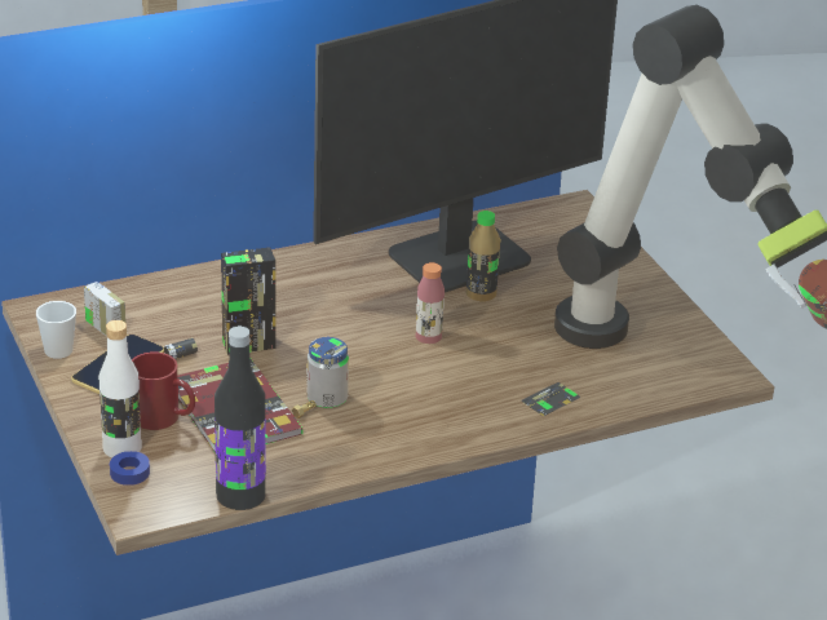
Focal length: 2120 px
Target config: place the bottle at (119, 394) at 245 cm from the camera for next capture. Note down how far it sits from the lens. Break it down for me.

True span: about 5.9 cm
Endpoints: (99, 389), (138, 387)
Span in pixels = sqrt((138 - 99)^2 + (389 - 387)^2) = 39 px
Distance from the camera = focal length * true span / span in pixels = 2120 * 5.9 / 39 = 320.7 cm
